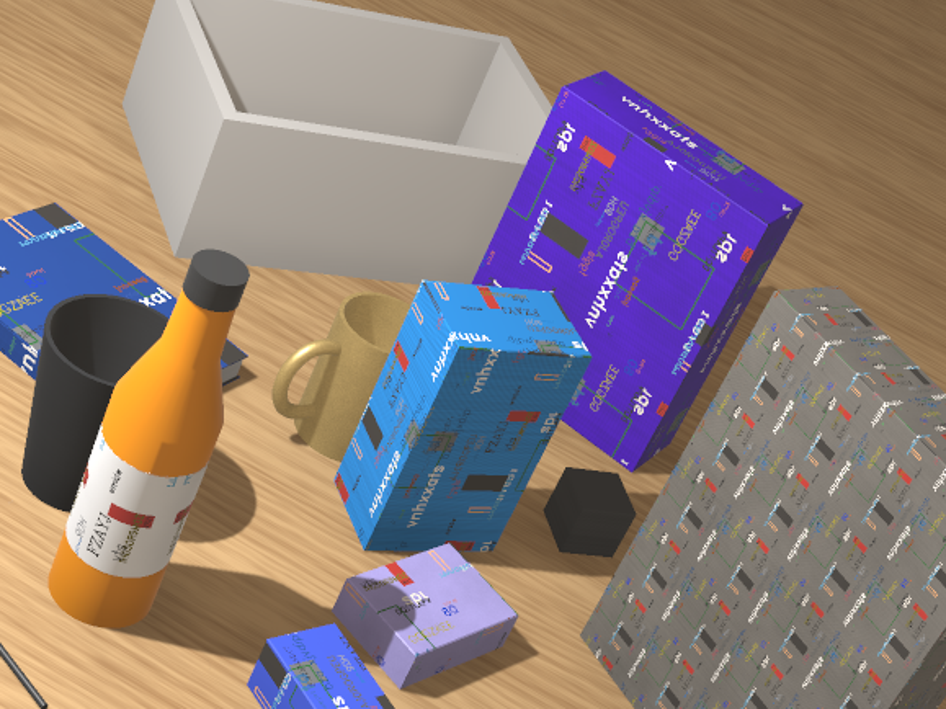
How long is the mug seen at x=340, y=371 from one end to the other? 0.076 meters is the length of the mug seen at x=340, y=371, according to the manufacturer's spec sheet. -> 0.076 meters.
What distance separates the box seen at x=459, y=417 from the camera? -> 0.846 meters.
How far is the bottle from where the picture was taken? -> 0.731 meters.
